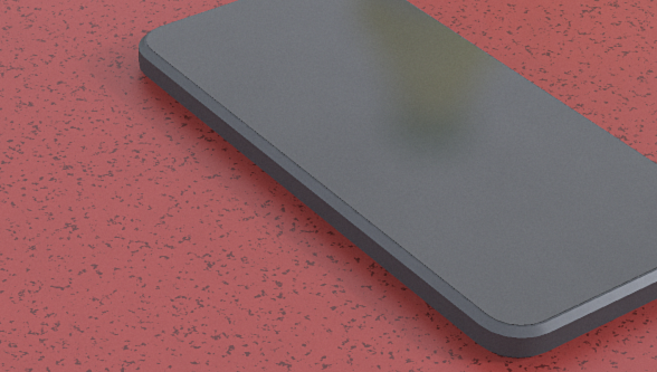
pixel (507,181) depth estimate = 435 mm.
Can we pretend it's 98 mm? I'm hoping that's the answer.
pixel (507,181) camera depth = 435 mm.
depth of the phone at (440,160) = 442 mm.
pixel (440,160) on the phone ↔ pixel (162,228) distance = 64 mm.
